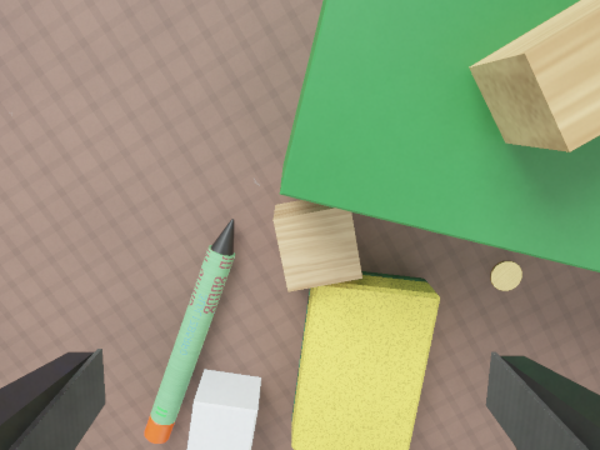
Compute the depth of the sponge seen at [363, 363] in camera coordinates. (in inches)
~10 inches.
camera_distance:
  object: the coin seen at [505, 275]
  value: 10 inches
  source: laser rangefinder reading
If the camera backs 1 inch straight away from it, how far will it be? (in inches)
11 inches.
